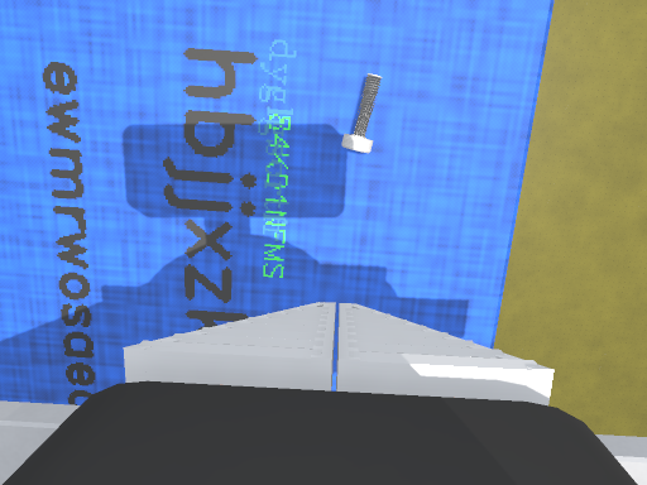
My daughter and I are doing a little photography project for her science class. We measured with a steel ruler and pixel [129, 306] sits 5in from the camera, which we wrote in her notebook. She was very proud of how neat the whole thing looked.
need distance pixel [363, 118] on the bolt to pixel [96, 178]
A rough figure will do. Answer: about 3in
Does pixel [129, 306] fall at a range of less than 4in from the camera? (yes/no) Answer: no
